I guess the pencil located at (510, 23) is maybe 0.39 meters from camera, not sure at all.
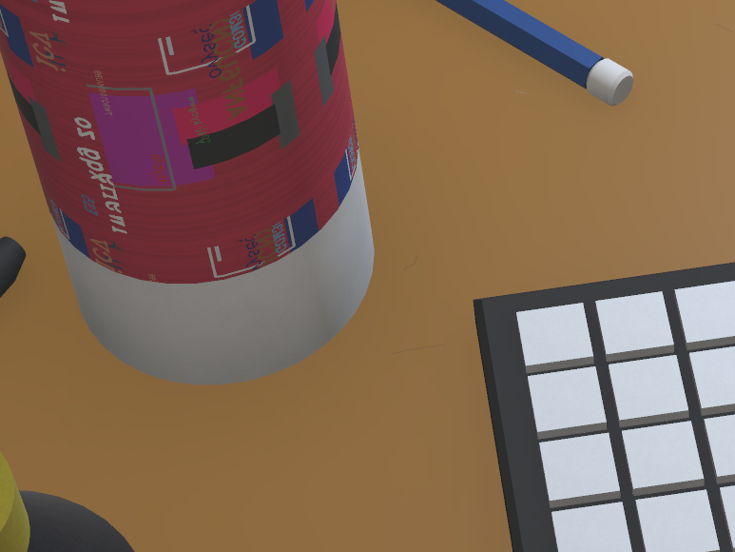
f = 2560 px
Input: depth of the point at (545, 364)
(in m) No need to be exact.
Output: 0.6 meters
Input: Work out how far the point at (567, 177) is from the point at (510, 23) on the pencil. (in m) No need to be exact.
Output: 0.05 meters
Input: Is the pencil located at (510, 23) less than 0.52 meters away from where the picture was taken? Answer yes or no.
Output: no
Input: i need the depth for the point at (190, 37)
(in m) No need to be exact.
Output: 0.53 meters
